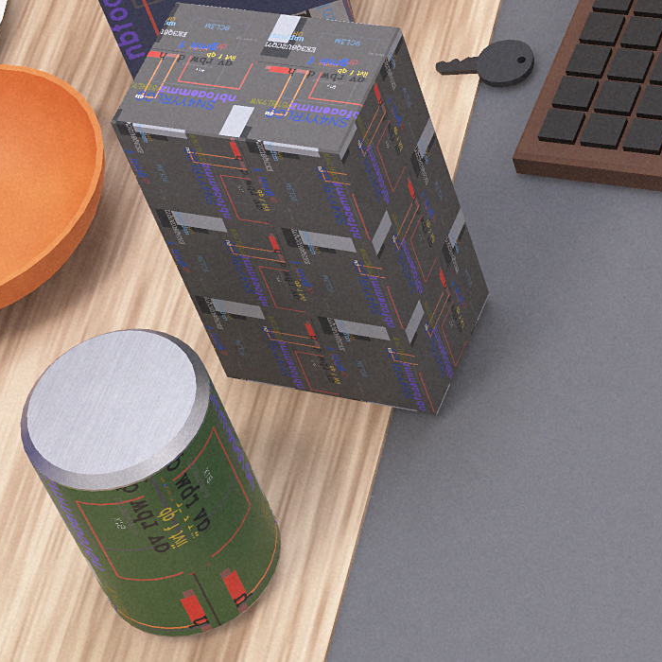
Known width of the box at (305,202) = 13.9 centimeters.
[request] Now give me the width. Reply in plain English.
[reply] The true width of the box at (305,202) is 13.9 centimeters.
